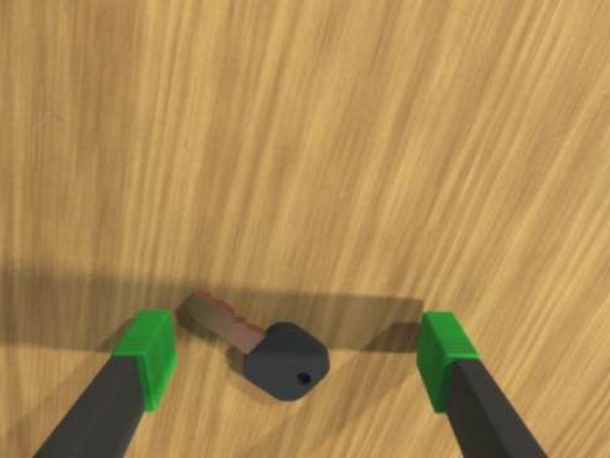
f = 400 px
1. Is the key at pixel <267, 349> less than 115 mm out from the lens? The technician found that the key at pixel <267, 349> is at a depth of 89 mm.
yes
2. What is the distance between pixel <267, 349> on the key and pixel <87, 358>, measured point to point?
It comes to 43 mm.
